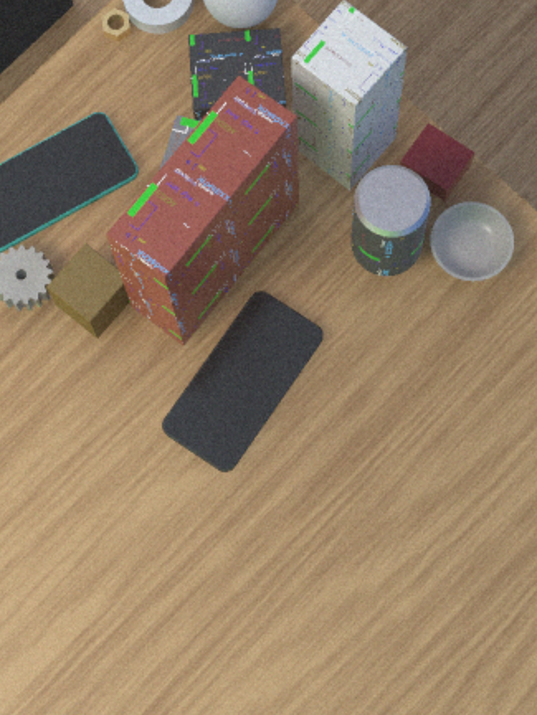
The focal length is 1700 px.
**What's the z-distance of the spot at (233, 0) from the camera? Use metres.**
1.58

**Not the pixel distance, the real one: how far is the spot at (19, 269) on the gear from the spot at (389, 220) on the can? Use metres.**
0.35

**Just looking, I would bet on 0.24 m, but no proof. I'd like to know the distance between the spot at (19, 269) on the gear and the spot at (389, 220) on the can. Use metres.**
0.35

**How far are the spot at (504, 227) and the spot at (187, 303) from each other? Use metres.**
0.31

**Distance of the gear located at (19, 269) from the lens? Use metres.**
1.56

